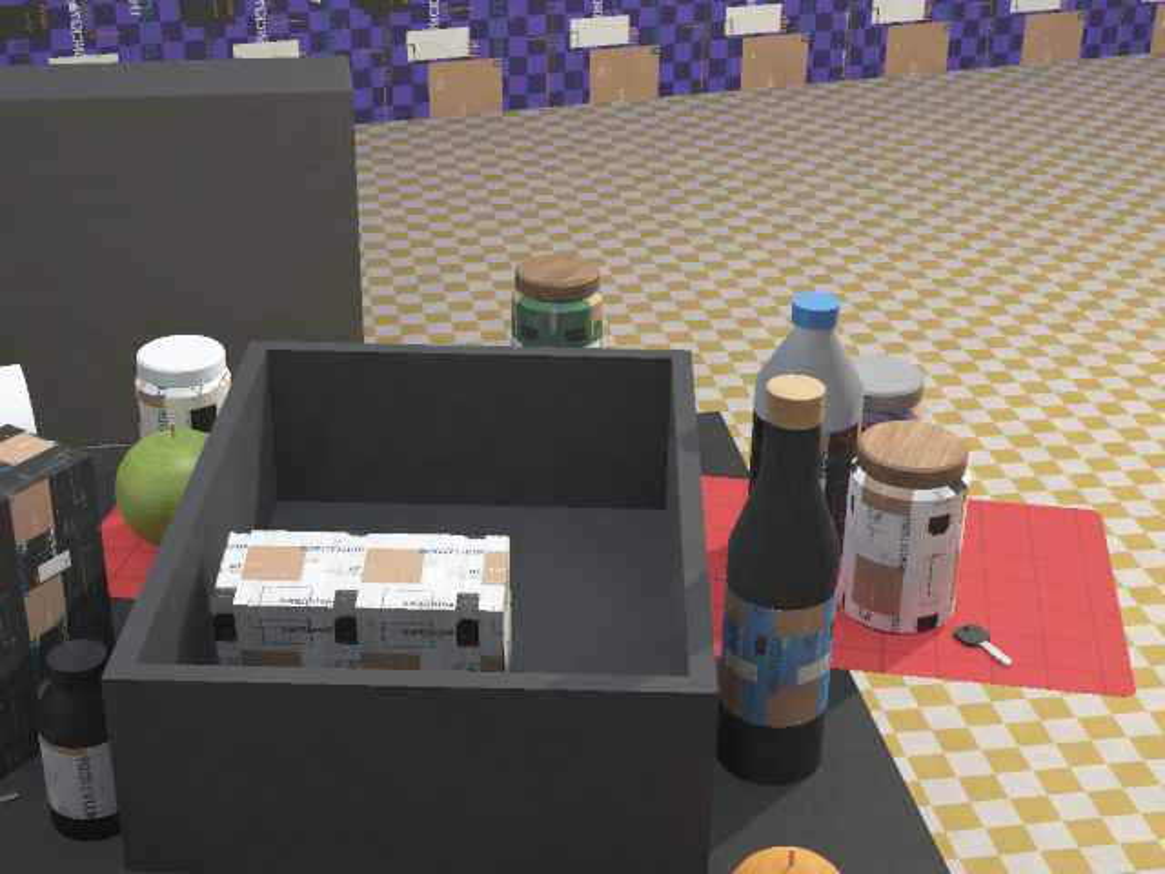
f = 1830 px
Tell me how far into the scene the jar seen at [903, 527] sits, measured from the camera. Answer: roughly 1107 millimeters
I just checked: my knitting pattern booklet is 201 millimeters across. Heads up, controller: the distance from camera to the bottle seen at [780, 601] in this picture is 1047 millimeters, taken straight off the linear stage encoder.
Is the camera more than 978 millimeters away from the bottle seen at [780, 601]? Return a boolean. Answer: true
